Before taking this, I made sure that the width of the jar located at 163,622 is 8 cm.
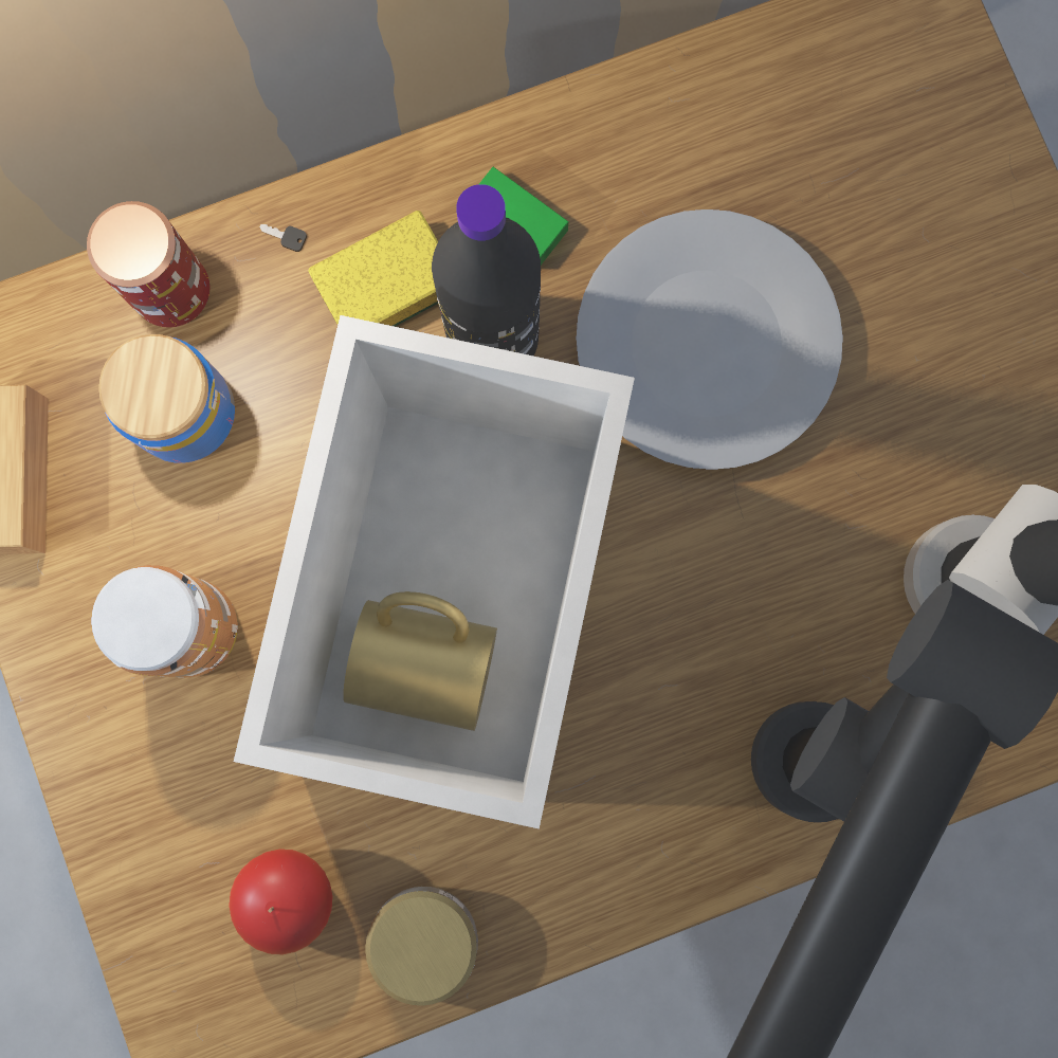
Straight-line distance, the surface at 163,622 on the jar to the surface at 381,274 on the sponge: 34 cm.
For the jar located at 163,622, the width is 8 cm.
